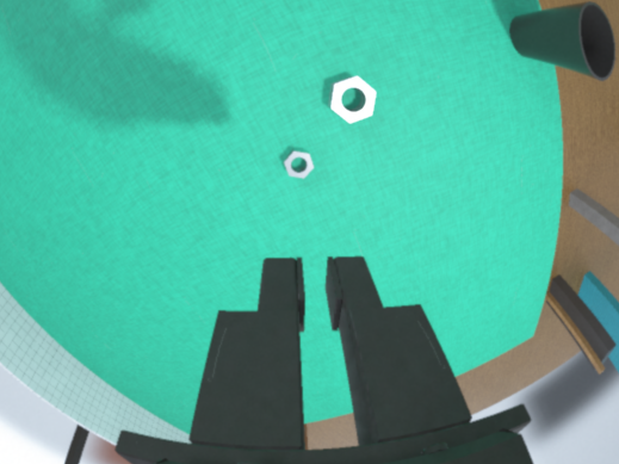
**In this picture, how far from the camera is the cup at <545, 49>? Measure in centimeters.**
17.8 cm

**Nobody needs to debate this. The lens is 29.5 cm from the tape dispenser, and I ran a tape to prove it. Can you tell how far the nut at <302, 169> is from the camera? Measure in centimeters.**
28.5 cm

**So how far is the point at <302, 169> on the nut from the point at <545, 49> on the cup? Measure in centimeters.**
29.4 cm

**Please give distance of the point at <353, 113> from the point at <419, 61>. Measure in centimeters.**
9.5 cm

